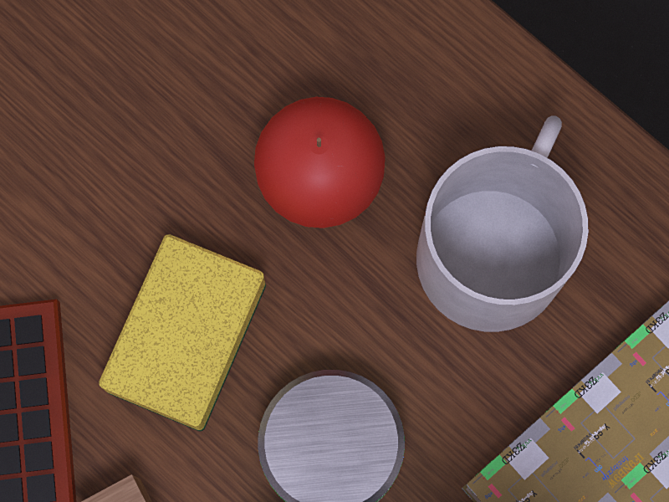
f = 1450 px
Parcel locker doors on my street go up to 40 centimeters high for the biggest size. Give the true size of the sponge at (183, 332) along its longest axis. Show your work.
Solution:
Distance ≈ 85.3 cm
Endpoints: (149, 410), (217, 253)
Apparent size = √((217 - 149)² + (410 - 253)²) = 171 px
Actual size = distance · apparent size / focal length = 85.3 · 171 / 1450 = 10.1 cm
